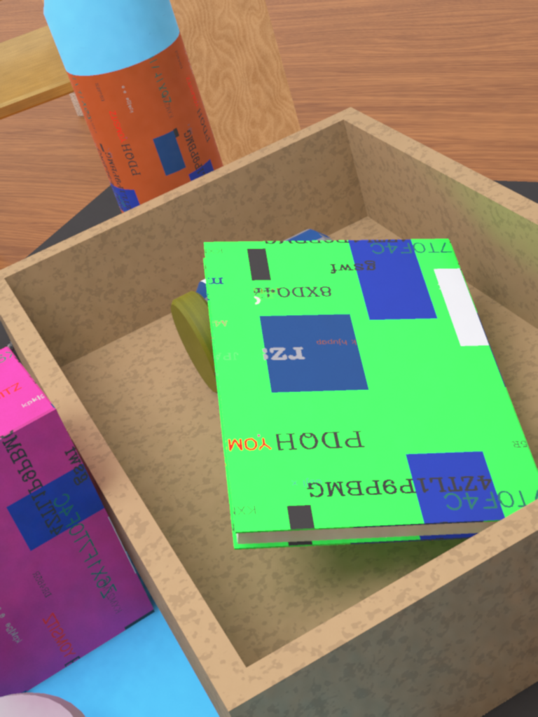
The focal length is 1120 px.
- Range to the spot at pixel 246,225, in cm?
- 71.6 cm, roughly.
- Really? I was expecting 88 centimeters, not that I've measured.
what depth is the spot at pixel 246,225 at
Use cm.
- I'd say 71.6 cm.
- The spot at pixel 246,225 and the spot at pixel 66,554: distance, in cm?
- I'd say 30.2 cm.
